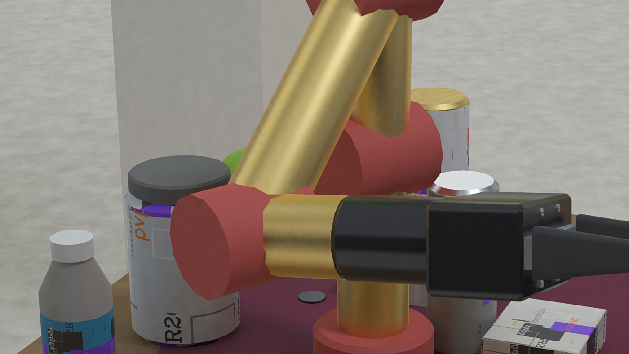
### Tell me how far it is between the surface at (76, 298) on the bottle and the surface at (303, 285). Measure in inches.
11.7 inches

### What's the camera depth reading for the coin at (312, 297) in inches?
50.8 inches

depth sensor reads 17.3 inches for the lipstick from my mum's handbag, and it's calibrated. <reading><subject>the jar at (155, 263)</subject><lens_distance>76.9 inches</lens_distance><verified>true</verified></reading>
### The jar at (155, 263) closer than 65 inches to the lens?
no

